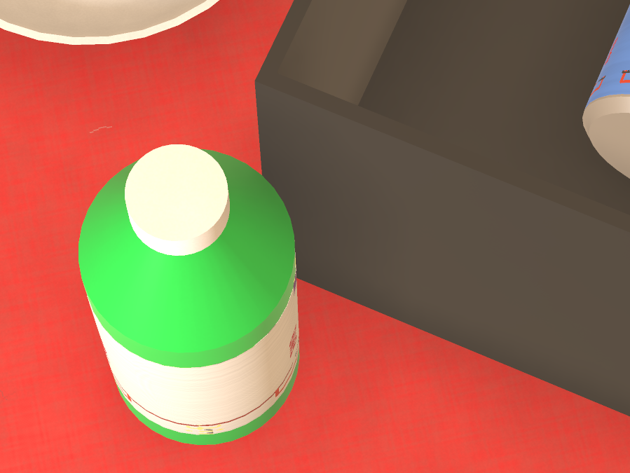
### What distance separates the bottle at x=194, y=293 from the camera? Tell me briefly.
It's about 68.3 centimetres away.

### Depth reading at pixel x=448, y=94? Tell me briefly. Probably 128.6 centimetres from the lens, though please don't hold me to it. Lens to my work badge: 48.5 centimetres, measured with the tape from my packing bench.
84.6 centimetres.

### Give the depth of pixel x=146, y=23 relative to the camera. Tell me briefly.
Roughly 83.4 centimetres from the viewpoint.

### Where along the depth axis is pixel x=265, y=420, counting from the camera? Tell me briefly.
80.5 centimetres, roughly.

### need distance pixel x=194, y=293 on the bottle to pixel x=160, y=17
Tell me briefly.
They're about 18.3 centimetres apart.

